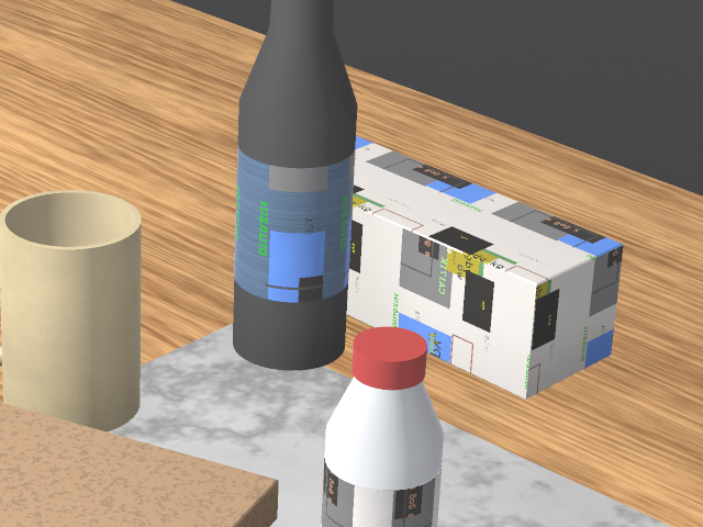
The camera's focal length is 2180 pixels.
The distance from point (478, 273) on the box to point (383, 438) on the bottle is 254 mm.
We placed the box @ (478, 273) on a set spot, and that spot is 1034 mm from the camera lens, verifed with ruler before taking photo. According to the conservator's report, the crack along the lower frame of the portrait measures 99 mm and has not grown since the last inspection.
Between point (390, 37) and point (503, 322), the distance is 2253 mm.
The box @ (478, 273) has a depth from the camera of 1034 mm.
